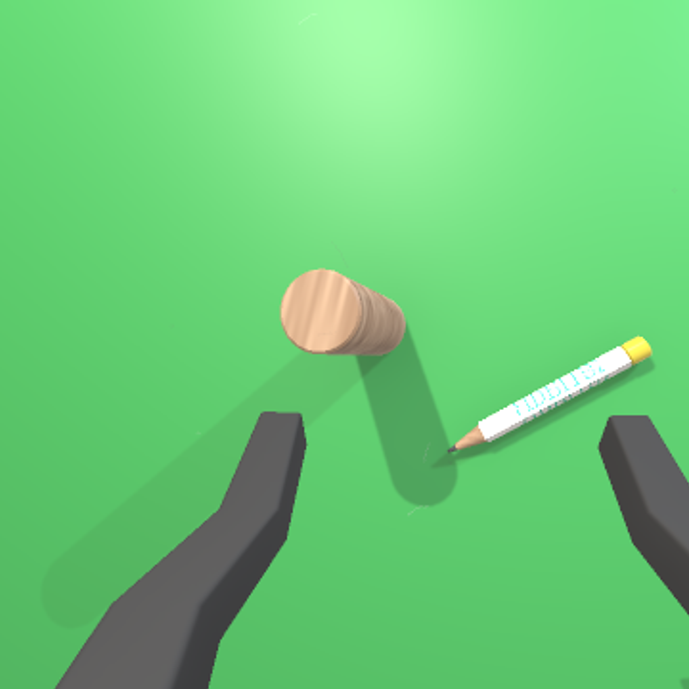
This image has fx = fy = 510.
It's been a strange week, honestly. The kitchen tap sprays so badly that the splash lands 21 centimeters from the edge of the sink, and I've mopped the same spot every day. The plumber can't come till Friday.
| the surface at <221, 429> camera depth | 26 centimeters. |
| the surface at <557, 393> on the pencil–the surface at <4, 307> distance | 29 centimeters. |
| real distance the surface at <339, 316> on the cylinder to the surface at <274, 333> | 10 centimeters. |
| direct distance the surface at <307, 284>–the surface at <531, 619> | 17 centimeters. |
